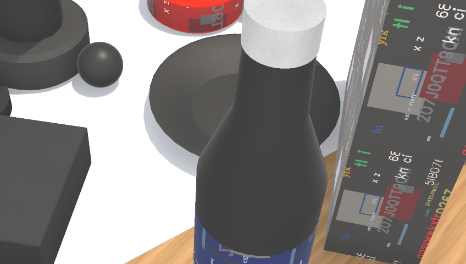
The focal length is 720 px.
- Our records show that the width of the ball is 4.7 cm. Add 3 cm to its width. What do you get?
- 7.7 cm.
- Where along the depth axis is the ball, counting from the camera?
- ~73.8 cm.
